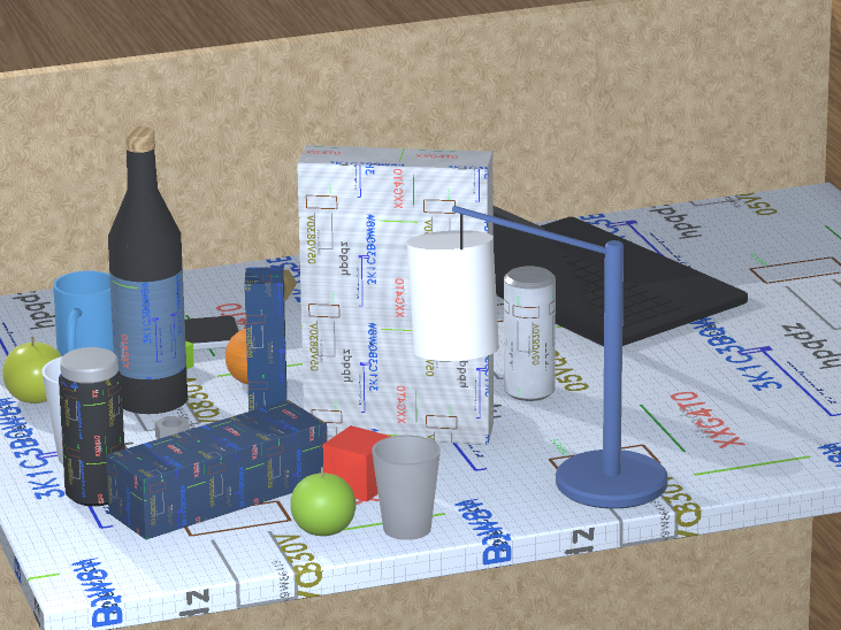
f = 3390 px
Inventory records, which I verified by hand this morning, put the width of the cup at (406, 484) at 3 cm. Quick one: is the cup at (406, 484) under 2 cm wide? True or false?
False
